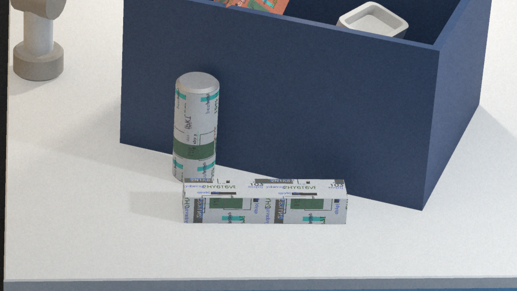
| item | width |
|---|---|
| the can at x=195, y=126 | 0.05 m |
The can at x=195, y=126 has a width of 0.05 m.
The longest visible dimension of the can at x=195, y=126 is 0.12 m.
